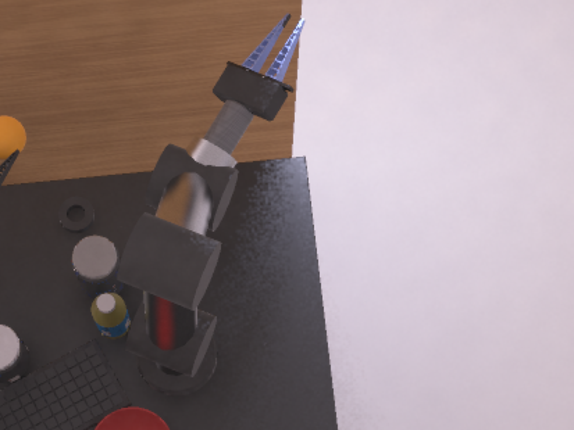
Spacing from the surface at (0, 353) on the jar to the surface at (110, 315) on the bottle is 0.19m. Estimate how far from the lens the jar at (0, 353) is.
2.47m.
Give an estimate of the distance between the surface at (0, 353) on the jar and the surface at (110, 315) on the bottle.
I'll go with the given 0.19m.
